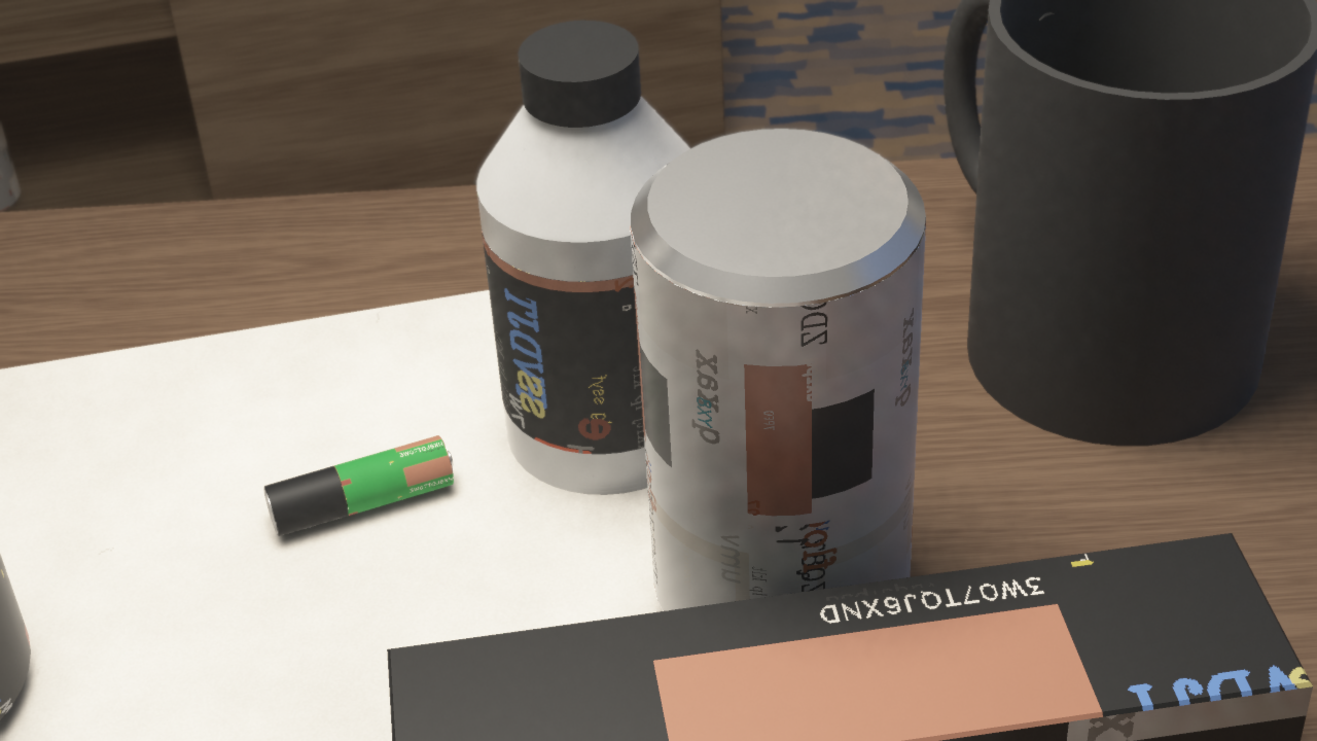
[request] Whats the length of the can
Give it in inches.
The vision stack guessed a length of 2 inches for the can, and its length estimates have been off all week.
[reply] 4
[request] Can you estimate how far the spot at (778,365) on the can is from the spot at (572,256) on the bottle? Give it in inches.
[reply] 3
